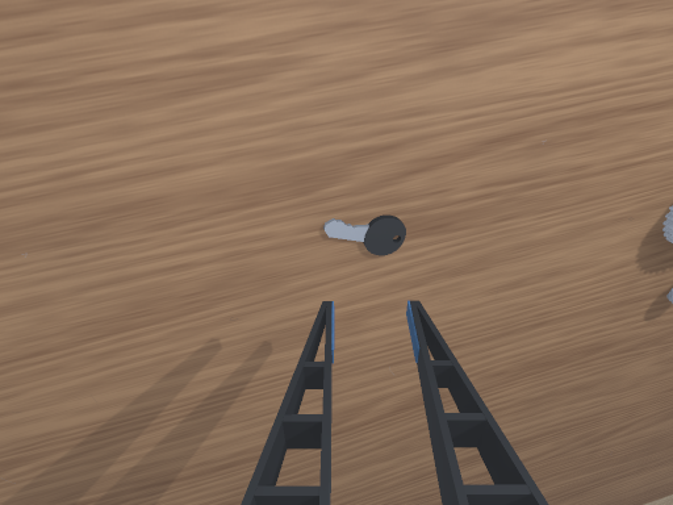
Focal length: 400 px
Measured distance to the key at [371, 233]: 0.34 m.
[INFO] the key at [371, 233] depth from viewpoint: 0.34 m
